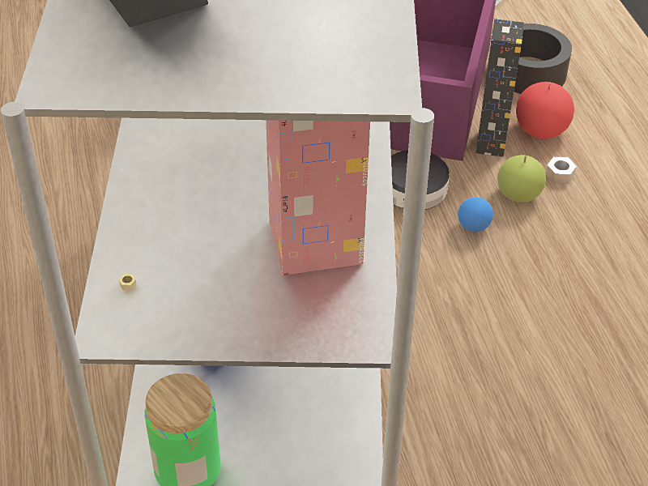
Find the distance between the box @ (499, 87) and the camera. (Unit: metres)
1.442 m.

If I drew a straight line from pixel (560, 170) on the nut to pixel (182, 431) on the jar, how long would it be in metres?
0.654 m.

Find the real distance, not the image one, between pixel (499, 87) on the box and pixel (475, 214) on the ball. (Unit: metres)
0.172 m.

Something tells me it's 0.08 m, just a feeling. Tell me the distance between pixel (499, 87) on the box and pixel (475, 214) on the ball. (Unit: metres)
0.172 m.

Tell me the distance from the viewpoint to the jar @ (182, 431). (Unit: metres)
1.067 m.

